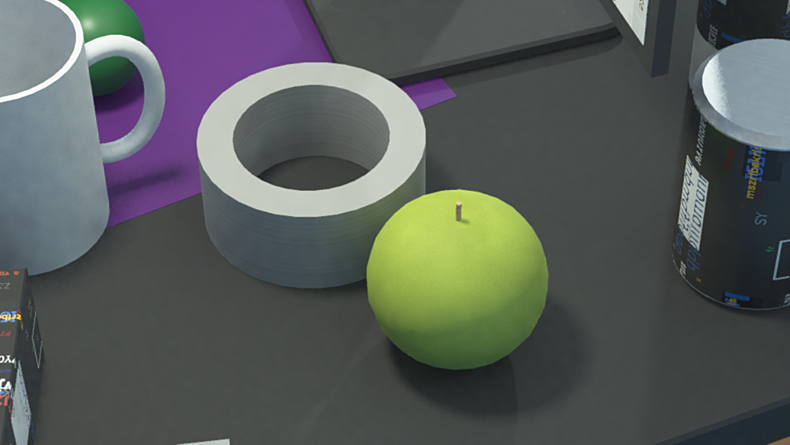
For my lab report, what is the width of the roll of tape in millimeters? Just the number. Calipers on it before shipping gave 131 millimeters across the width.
131
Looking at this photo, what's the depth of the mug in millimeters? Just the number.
1067
